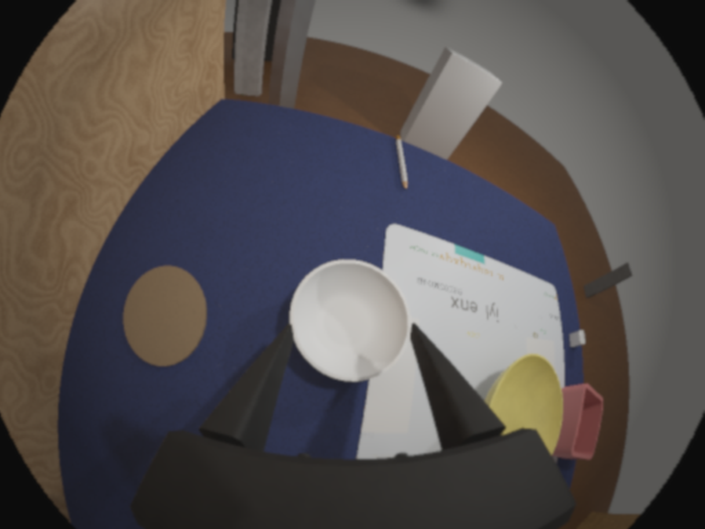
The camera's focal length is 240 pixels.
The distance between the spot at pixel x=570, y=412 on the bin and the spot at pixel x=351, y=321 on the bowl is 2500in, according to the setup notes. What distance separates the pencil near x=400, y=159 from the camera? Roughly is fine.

about 14in

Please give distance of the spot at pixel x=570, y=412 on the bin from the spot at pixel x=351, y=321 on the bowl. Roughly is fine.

I think there's been a mix-up: it looks like 16in, not 2500in.

